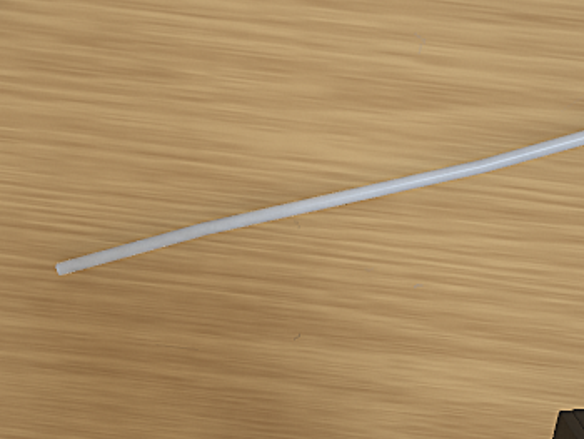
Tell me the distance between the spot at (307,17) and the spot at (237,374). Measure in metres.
0.115m
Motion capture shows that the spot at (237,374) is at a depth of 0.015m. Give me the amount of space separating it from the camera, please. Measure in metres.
It looks closer to 0.237m, so I'd double-check that 0.015m.
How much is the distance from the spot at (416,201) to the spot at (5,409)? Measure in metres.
0.156m
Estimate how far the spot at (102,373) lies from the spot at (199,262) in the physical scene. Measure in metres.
0.054m
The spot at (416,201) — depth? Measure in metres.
0.216m
